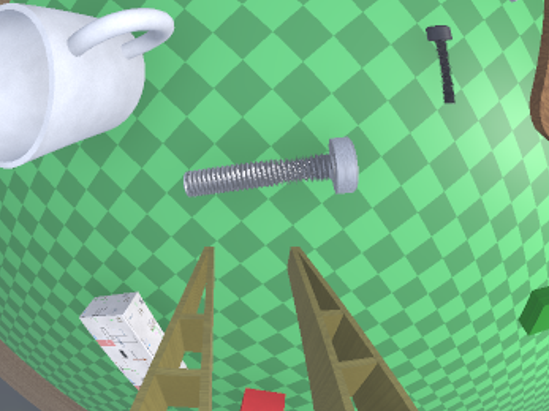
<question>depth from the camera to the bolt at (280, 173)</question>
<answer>157 millimetres</answer>
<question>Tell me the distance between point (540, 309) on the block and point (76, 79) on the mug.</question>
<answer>379 millimetres</answer>
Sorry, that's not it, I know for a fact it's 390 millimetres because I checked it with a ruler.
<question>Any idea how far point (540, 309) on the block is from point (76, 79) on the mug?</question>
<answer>390 millimetres</answer>
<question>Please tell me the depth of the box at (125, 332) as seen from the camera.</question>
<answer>208 millimetres</answer>
